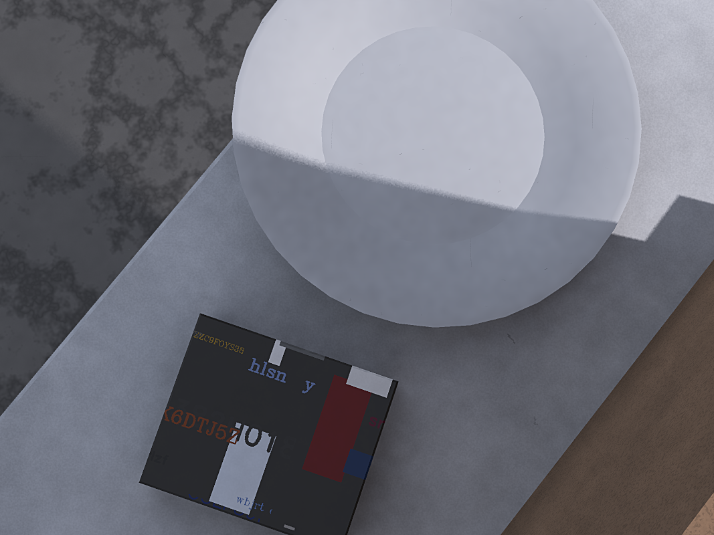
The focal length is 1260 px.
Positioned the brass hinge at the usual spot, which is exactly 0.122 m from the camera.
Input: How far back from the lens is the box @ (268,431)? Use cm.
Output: 49.5 cm
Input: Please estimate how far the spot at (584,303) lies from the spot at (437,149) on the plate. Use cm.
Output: 9 cm
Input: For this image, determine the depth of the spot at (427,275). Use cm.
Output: 52.2 cm
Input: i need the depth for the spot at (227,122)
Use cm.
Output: 130.4 cm
